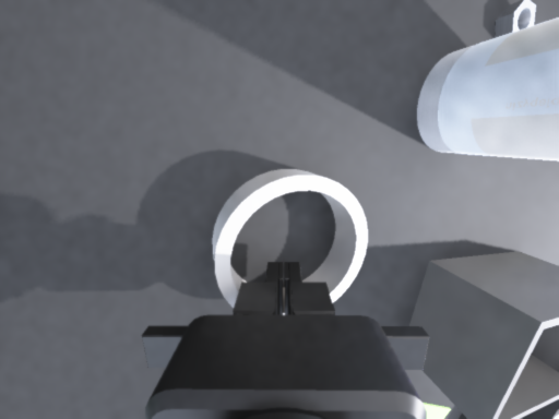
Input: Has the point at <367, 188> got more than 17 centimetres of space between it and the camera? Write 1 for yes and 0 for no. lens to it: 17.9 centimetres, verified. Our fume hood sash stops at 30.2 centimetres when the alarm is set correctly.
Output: 1.
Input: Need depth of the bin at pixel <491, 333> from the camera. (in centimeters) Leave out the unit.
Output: 18.1
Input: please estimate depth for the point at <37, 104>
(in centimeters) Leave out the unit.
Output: 10.6
